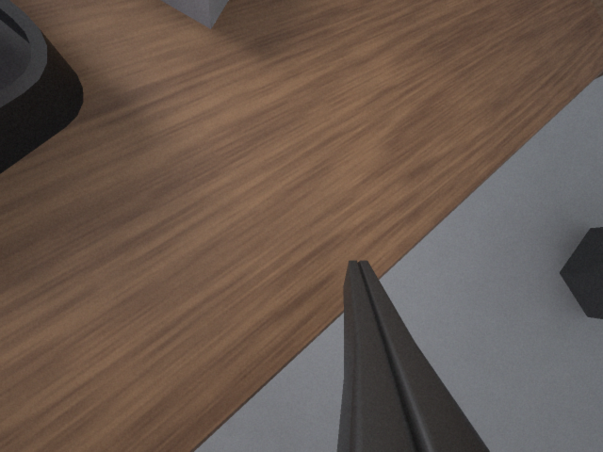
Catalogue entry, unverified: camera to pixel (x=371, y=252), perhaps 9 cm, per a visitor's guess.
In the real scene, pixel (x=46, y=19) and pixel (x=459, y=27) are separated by 22 cm, point to point.
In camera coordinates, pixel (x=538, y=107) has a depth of 17 cm.
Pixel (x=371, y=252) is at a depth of 11 cm.
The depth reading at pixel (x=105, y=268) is 8 cm.
